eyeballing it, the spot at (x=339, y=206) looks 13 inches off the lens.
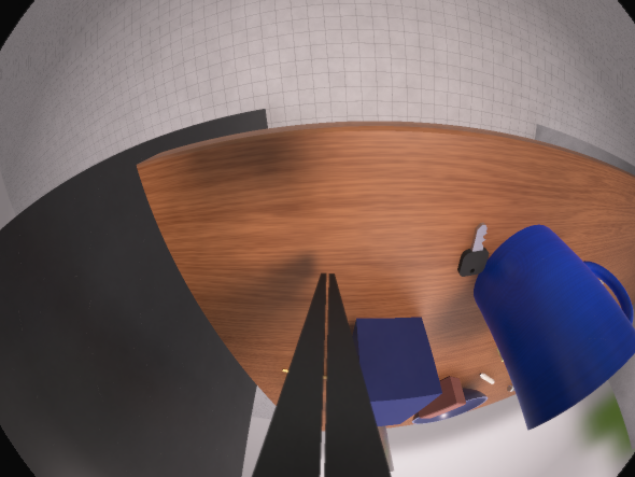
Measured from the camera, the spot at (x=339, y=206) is 5 inches away.
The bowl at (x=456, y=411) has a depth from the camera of 12 inches.
